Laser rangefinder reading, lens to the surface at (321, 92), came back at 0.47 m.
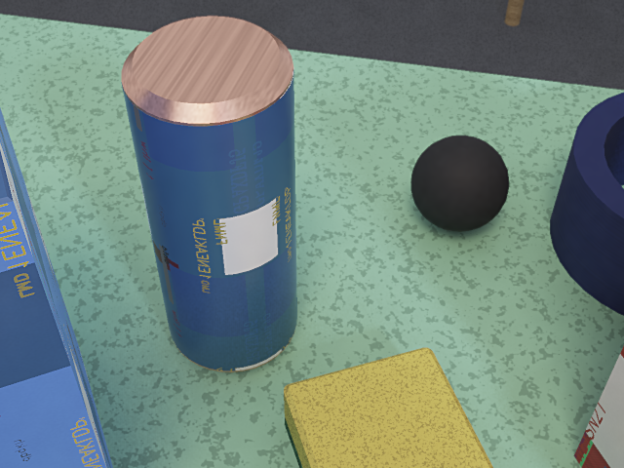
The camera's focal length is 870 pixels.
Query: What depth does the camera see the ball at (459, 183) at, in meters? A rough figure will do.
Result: 0.37 m
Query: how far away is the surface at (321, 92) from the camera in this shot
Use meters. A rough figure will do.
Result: 0.47 m
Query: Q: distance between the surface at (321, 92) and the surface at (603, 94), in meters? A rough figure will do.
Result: 0.15 m
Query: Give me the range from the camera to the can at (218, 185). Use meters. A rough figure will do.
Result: 0.27 m
